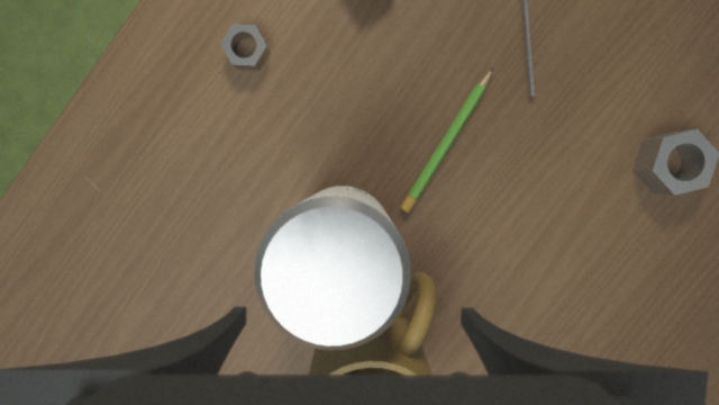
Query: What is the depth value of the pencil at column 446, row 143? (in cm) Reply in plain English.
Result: The depth is 28.3 cm.
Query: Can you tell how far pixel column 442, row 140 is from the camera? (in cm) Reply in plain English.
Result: Around 28.9 cm.
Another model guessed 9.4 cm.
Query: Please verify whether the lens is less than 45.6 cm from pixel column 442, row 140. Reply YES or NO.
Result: YES.
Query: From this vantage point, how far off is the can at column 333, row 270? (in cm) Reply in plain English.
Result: That's 17.2 cm.
